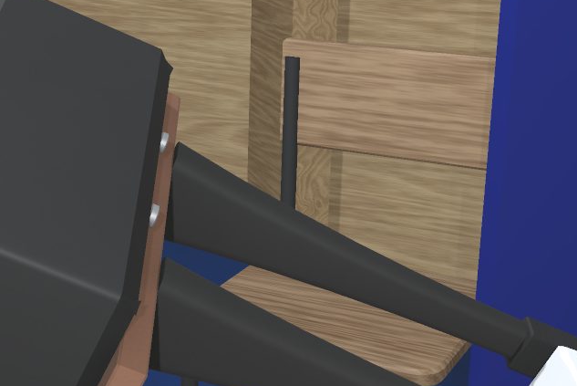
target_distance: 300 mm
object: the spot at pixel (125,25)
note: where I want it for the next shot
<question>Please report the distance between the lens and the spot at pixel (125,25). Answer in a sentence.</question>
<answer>The camera is separated from the spot at pixel (125,25) by 3708 mm.</answer>
